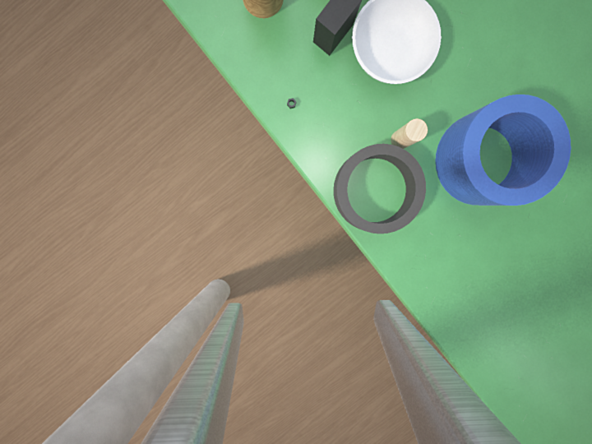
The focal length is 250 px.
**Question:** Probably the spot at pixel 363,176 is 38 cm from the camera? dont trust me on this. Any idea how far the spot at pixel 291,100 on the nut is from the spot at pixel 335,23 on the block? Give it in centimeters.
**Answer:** 8.3

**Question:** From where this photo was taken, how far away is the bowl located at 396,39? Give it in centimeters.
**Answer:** 28.1

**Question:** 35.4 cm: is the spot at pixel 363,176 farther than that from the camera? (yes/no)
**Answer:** No

